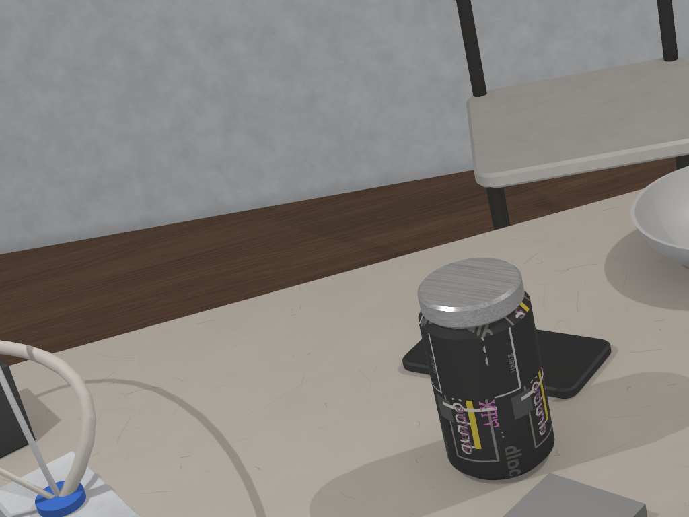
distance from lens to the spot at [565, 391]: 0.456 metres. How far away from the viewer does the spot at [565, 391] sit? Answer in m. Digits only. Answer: 0.456
